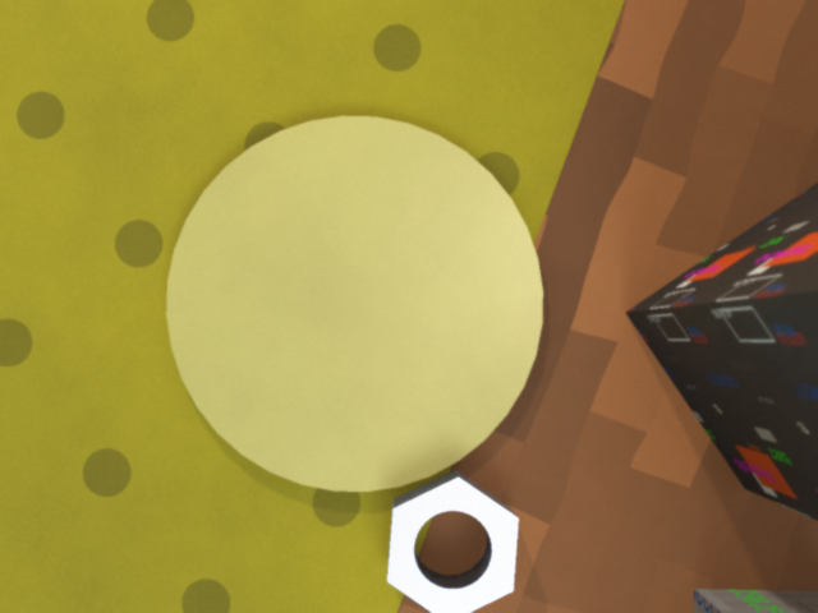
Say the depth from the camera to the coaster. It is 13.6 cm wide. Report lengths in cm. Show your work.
Physical size ≈ 13.6 cm (from the question)
Edges: (166, 303), (542, 303)
Size in the image = 542 − 166 = 376 px
Focal length ≈ 1080 px
Depth = focal length × physical size / size in the image = 1080 × 13.6 / 376 = 39.1 cm
